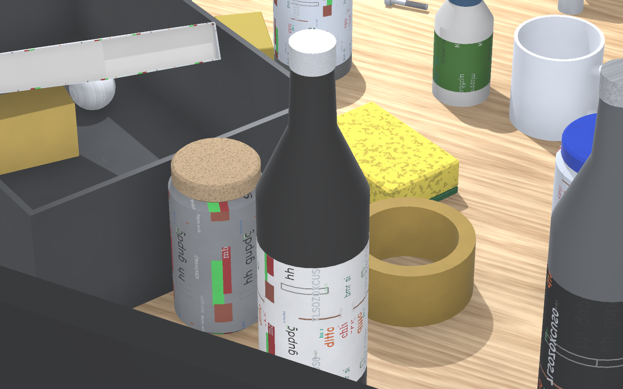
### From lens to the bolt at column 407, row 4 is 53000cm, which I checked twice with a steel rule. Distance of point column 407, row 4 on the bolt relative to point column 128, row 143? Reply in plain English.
Looks like 33cm.

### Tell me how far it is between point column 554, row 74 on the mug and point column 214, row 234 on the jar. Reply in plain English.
About 38cm.

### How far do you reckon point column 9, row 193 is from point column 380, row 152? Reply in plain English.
Around 34cm.

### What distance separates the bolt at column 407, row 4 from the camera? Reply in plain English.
It looks closer to 192cm, so I'd double-check that 53000cm.

